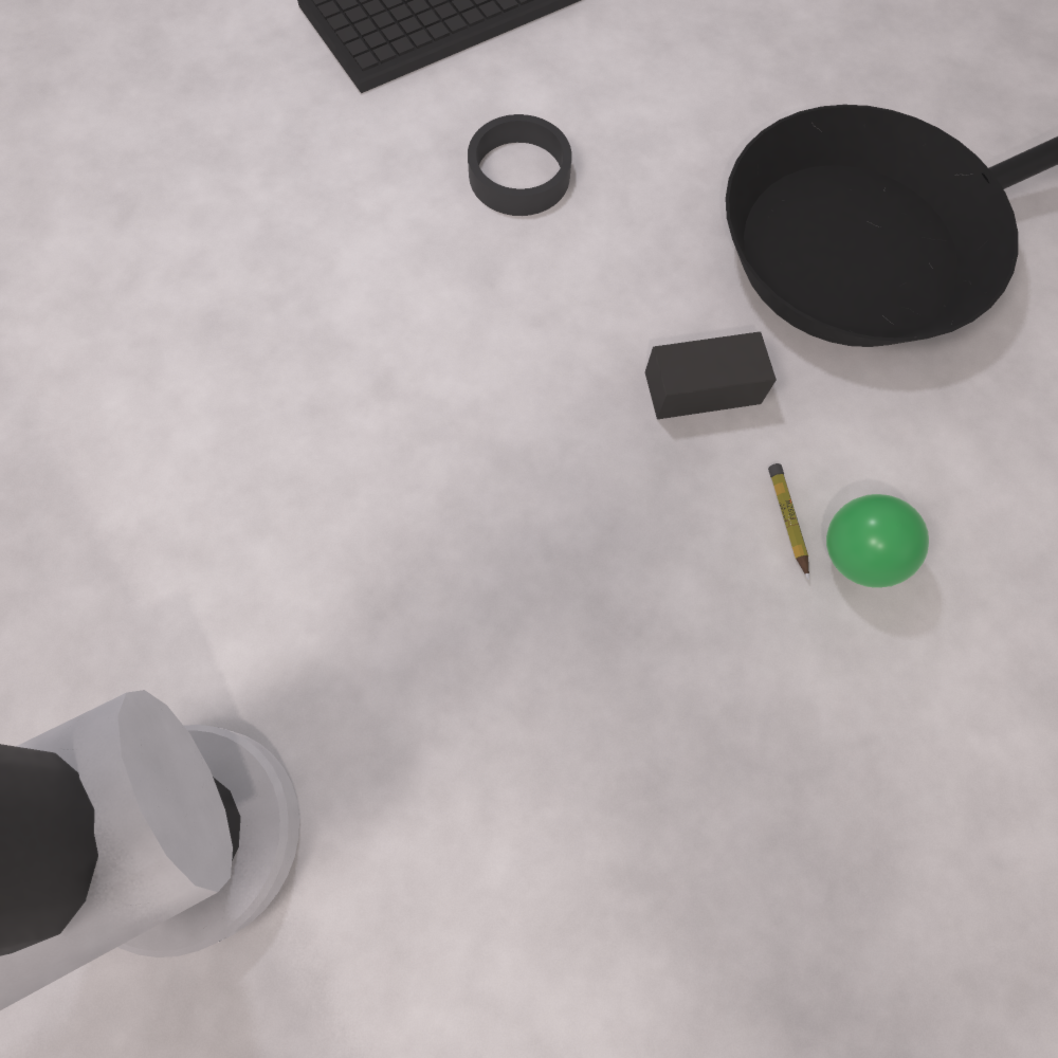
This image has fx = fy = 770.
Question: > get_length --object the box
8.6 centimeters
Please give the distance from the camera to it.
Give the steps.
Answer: True size ≈ 8.6 cm (your figure)
Edge pixels: (648, 384), (771, 365)
Size in pixels = √((771 − 648)² + (384 − 365)²) = 124 px
Depth = focal length × true size ÷ size in pixels = 770 × 8.6 ÷ 124 = 53.4 cm
